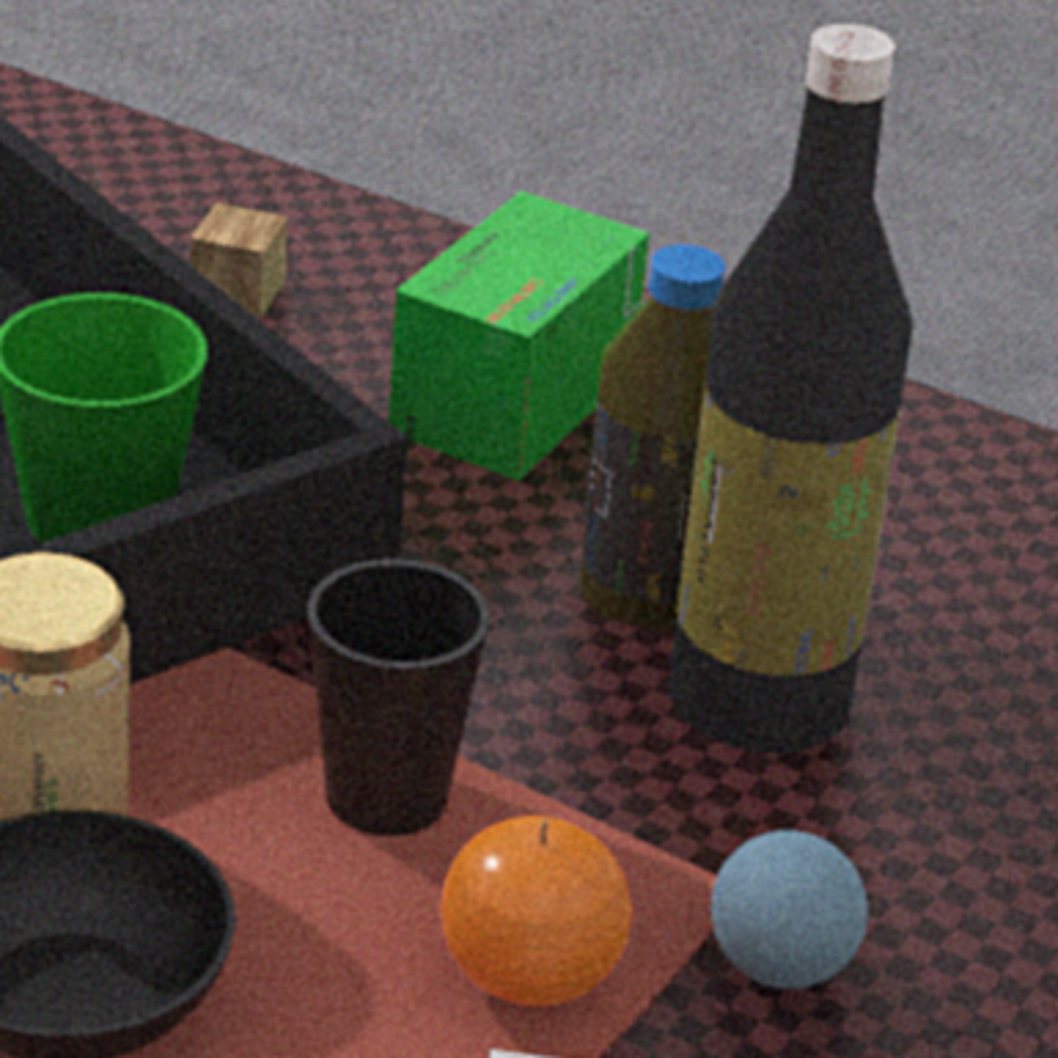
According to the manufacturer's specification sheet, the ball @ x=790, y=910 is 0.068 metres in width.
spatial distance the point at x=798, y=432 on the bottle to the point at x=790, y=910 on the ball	0.23 metres
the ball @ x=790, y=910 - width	0.068 metres
